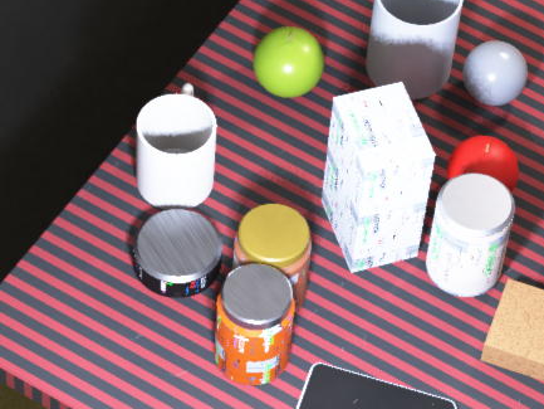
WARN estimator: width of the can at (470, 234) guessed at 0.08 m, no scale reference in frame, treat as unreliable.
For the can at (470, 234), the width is 0.07 m.
